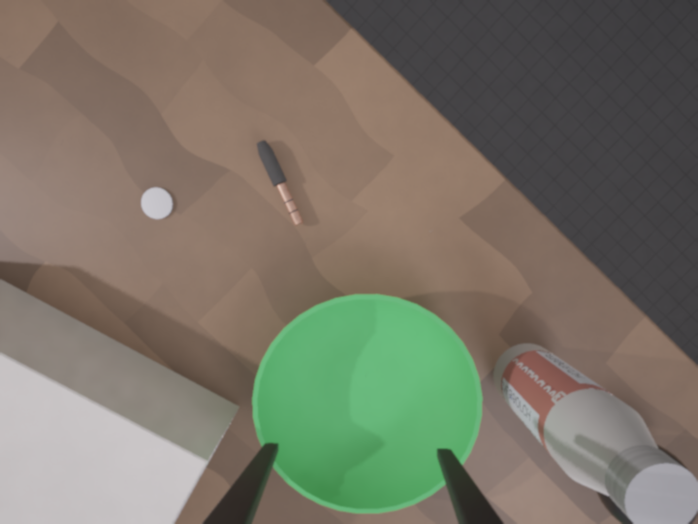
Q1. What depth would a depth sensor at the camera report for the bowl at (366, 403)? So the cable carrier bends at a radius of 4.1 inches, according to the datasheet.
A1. 11.4 inches

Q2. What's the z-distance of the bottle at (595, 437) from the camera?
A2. 7.3 inches

